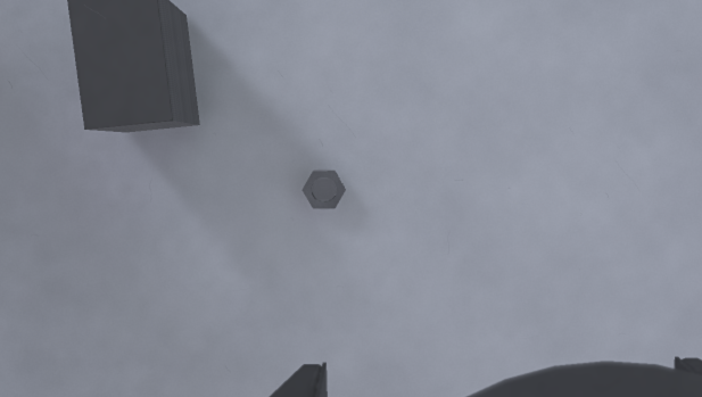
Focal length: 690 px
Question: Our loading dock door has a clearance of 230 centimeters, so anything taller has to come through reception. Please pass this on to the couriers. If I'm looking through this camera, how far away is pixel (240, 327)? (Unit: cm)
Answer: 36.7 centimeters.

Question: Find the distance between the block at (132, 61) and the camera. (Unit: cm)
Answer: 29.9 centimeters.

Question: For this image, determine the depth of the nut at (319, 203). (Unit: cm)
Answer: 35.2 centimeters.

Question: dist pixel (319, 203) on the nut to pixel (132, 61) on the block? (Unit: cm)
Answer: 11.1 centimeters.

